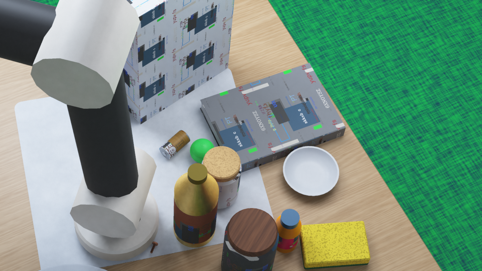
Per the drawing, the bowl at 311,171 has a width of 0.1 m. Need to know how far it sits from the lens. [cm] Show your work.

Real size ~ 10.0 cm, as given
Edge pixels: (283, 171), (338, 171)
Apparent size = 338 - 283 = 55 px
Focal length ~ 1050 px
Distance = focal length * real size / apparent size = 1050 * 10.0 / 55 = 190.9 cm
